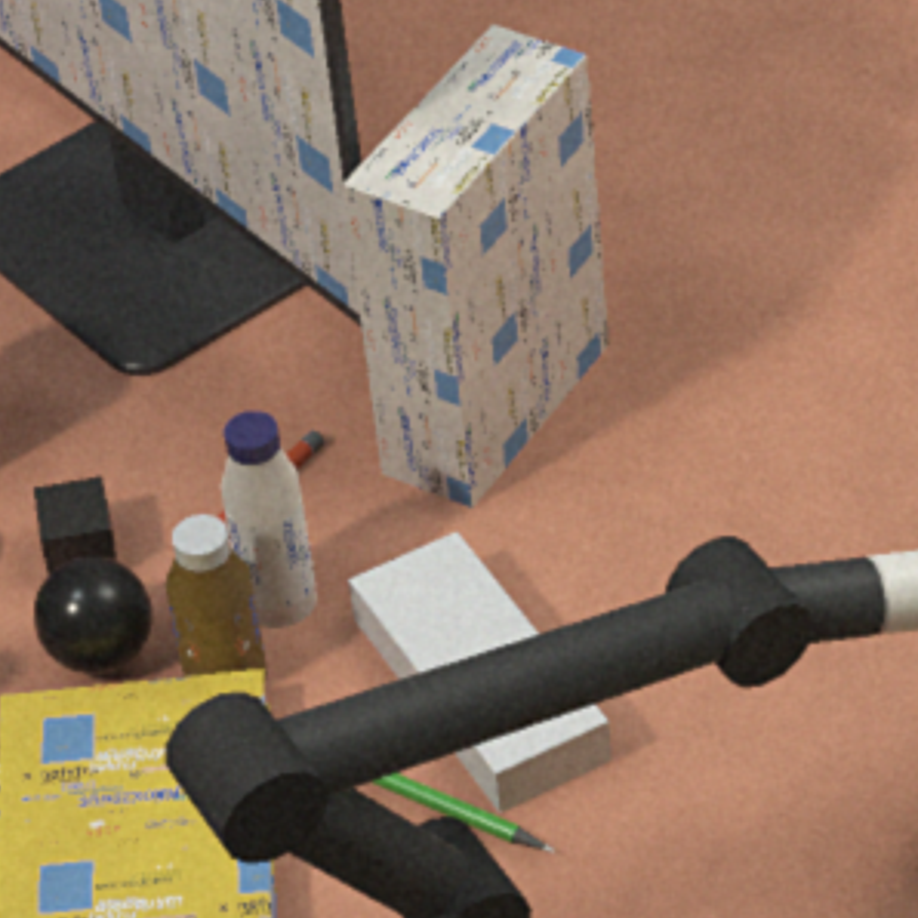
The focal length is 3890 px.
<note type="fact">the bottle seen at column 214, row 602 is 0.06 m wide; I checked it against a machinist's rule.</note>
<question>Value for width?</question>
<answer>0.06 m</answer>
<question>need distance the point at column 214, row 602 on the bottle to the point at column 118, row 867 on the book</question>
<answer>0.21 m</answer>
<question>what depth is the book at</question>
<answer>2.73 m</answer>
